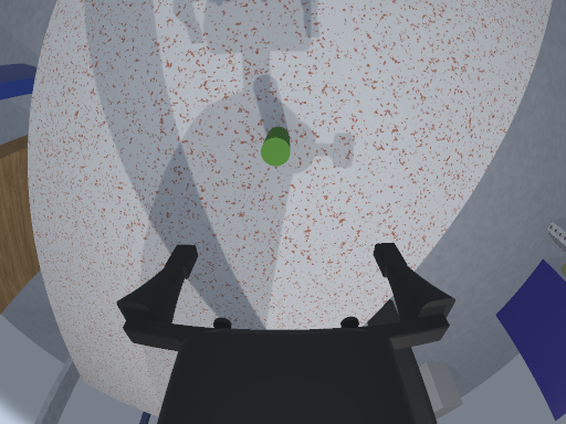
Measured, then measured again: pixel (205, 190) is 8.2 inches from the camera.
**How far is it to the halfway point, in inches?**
Going by the figure you gave, it's 4.1 inches.

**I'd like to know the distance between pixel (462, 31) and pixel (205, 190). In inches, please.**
Measured in 3D, the distance from pixel (462, 31) to pixel (205, 190) is 10.5 inches.

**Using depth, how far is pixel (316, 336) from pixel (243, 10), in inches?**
In the real scene, pixel (316, 336) and pixel (243, 10) are separated by 7.9 inches, point to point.

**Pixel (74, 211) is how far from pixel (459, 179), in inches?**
The direct distance between pixel (459, 179) and pixel (74, 211) works out to 15.9 inches.

